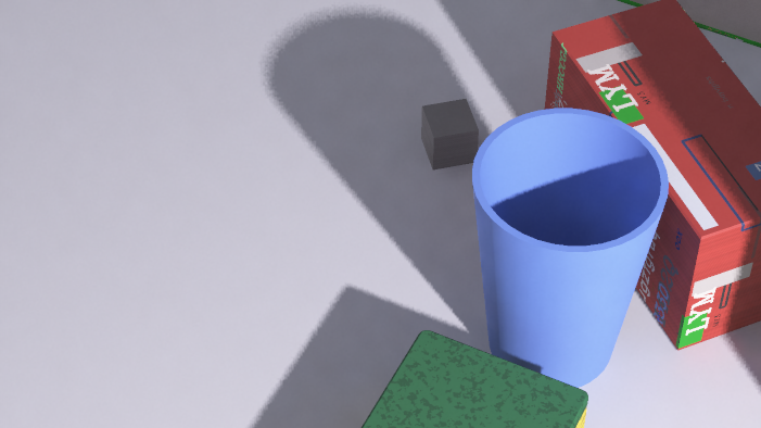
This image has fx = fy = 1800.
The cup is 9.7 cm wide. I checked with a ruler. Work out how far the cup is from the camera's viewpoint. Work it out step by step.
True size = 9.7 cm, as given
Endpoints: (476, 210), (641, 269)
Apparent size = √((641 − 476)² + (269 − 210)²) = 175 px
Distance = focal length × true size ÷ apparent size = 1800 × 9.7 ÷ 175 = 99.8 cm
